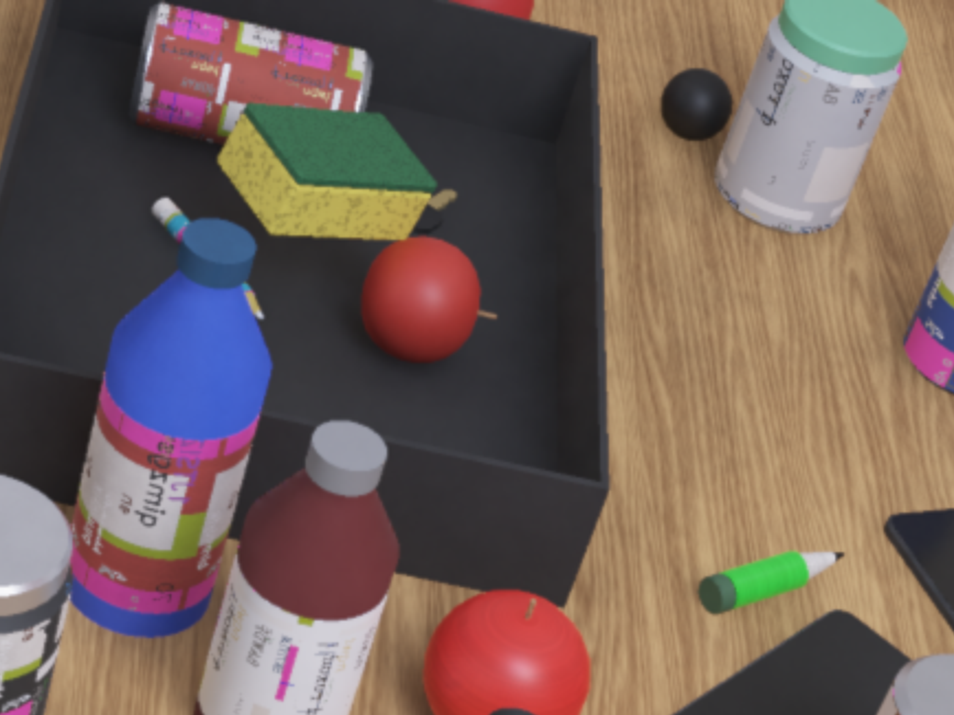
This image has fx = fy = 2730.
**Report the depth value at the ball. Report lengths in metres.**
Maybe 1.6 meters.

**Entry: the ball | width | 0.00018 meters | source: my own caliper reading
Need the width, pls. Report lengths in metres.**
It looks closer to 0.04 meters, so I'd double-check that 0.00018 meters.

